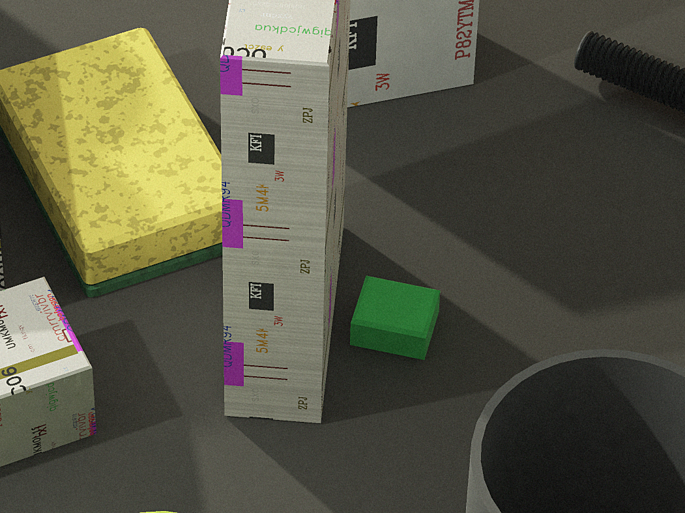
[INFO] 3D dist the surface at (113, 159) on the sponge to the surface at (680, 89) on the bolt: 21.1 centimeters
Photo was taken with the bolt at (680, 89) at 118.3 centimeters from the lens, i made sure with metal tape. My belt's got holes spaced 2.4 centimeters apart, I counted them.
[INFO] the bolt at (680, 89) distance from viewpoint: 118.3 centimeters
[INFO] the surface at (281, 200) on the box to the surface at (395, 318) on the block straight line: 11.1 centimeters
